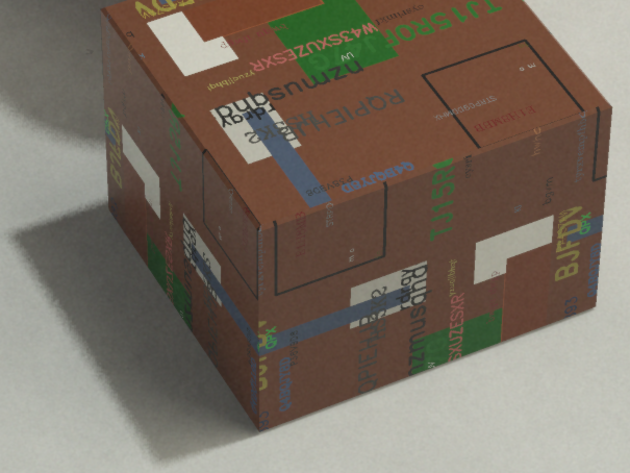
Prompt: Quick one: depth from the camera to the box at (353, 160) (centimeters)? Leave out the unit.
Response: 78.5

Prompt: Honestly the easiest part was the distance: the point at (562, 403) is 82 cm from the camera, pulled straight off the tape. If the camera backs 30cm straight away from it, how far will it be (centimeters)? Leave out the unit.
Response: 112

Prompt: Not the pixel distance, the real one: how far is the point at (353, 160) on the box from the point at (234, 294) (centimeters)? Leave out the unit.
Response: 3.9

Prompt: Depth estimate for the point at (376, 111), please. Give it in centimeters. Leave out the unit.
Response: 79.5

